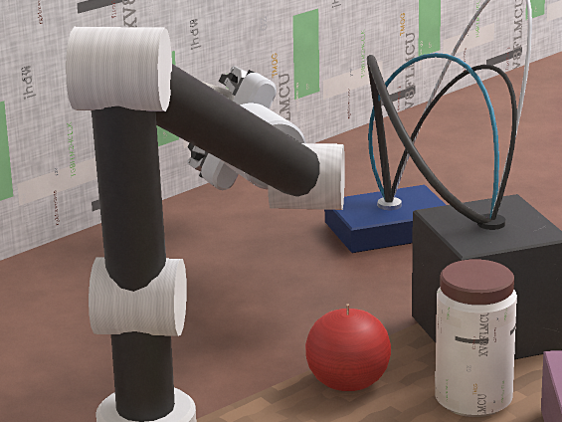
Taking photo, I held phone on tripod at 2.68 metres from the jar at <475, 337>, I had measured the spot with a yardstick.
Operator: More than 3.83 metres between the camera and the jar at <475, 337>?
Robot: nope
